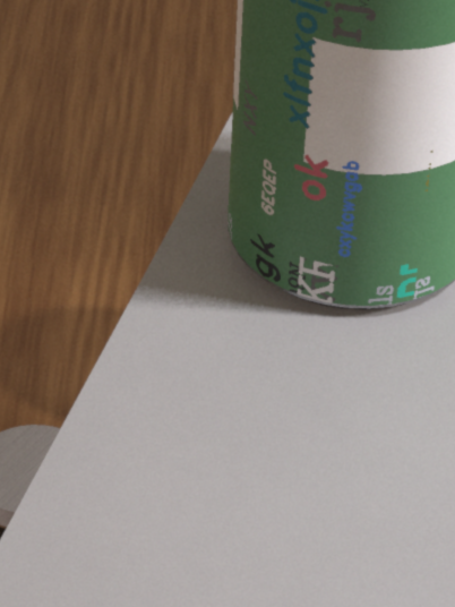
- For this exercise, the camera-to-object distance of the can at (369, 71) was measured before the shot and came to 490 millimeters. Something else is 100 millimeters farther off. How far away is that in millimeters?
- 590 millimeters.
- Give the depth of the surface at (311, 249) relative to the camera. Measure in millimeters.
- 532 millimeters.
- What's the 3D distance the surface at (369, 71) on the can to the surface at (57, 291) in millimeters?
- 506 millimeters.
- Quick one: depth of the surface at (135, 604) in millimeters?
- 461 millimeters.
